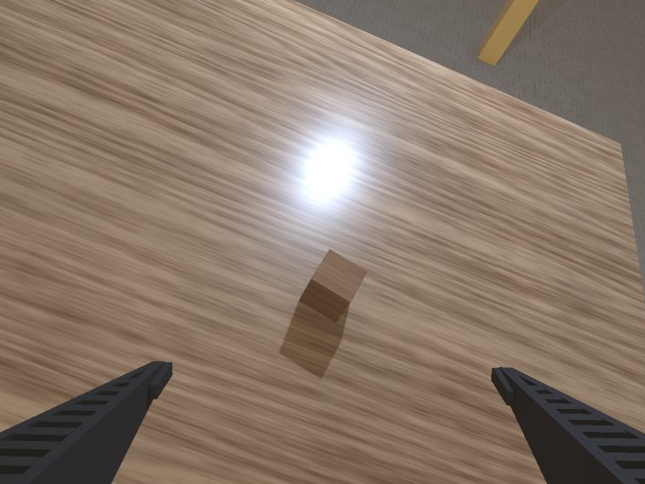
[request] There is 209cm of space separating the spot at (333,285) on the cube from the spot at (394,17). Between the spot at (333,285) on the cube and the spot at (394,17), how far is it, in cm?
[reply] 209
